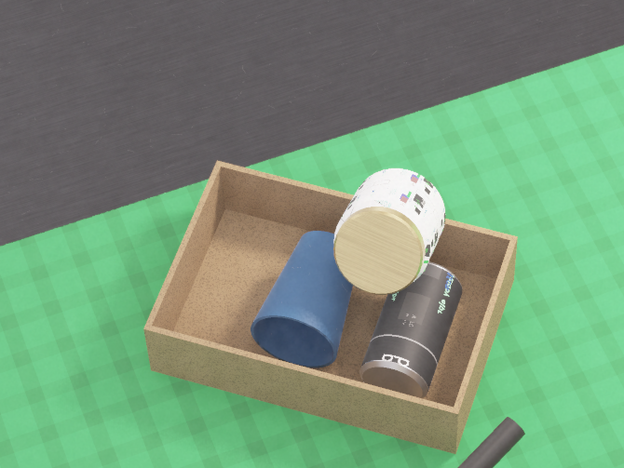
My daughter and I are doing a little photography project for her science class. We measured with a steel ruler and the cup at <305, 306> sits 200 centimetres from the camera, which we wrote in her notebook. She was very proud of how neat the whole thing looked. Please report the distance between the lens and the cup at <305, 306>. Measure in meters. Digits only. 2
